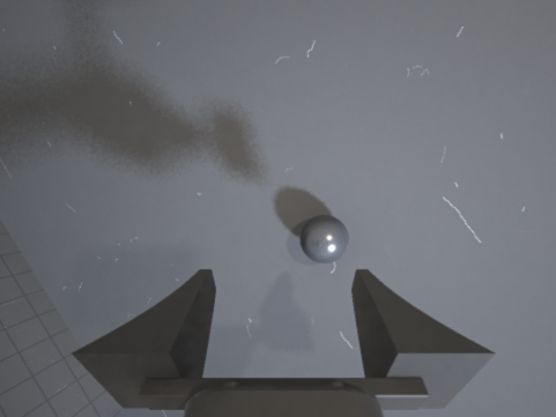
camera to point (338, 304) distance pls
~23.5 centimetres.
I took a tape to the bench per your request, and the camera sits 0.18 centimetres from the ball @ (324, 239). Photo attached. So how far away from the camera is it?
Roughly 19.4 centimetres. The 0.18 centimetres figure must have the wrong number or unit.
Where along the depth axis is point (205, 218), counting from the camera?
~27.2 centimetres.
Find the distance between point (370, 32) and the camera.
~20.8 centimetres.
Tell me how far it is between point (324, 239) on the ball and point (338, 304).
~7.8 centimetres.
